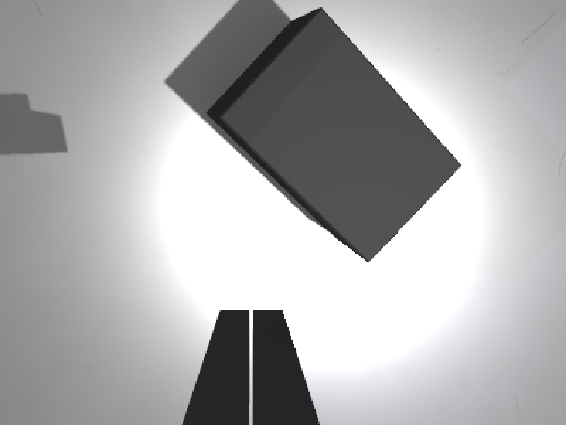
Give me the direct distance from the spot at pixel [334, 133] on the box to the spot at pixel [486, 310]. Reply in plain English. The vector from the spot at pixel [334, 133] on the box to the spot at pixel [486, 310] has a length of 16.1 centimetres.
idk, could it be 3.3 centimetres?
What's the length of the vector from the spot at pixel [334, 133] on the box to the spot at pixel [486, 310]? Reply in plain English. The 3D distance between the spot at pixel [334, 133] on the box and the spot at pixel [486, 310] comes to 16.1 centimetres.
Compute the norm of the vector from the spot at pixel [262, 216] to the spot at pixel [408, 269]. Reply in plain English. The direct distance between the spot at pixel [262, 216] and the spot at pixel [408, 269] works out to 8.8 centimetres.
